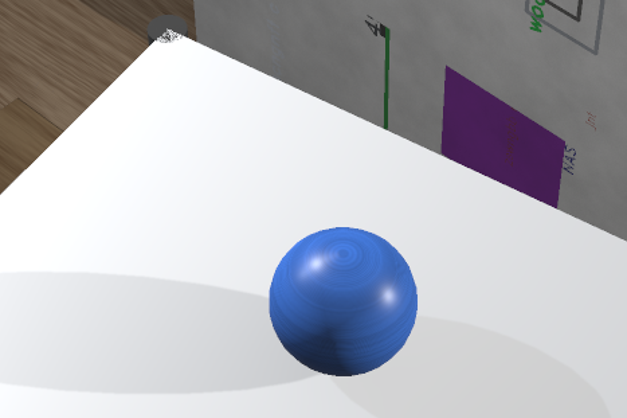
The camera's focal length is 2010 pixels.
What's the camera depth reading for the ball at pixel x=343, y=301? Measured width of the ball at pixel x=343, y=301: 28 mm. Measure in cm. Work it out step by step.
Actual size ≈ 2.8 cm (given)
Opposite edges: (269, 301), (416, 301)
Size in the image = 416 − 269 = 147 px
Depth = focal length × actual size ÷ size in the image = 2010 × 2.8 ÷ 147 = 38.3 cm
